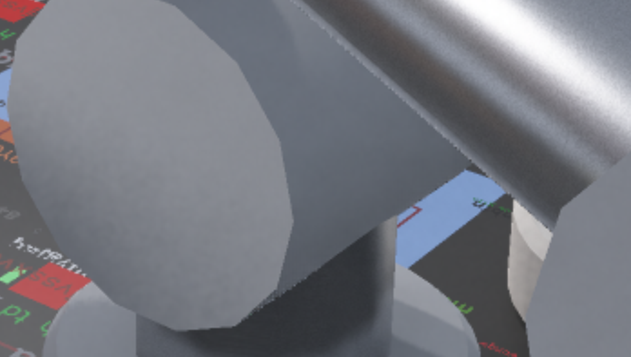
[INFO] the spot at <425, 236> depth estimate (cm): 79.3
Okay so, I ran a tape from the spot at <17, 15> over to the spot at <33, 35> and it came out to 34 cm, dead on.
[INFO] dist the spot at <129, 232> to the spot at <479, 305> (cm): 18.3
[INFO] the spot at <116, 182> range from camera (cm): 61.3
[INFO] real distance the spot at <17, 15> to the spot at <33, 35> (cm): 34
